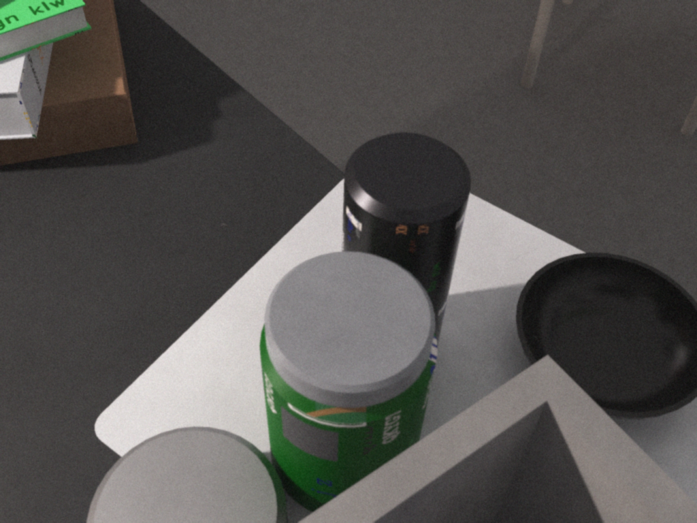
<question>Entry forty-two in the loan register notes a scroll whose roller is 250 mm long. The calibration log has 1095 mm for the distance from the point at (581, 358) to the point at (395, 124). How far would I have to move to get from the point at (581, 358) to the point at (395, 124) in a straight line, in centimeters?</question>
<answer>109.5 cm</answer>
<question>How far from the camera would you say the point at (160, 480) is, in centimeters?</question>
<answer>around 26.6 cm</answer>
